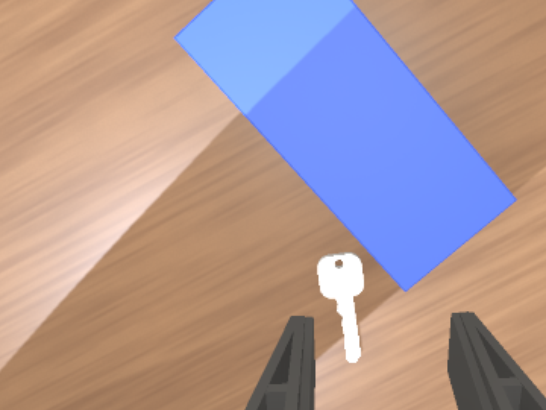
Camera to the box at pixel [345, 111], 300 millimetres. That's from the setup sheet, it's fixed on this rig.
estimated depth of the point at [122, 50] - 334 millimetres
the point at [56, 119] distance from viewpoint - 345 millimetres
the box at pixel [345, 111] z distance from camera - 300 millimetres
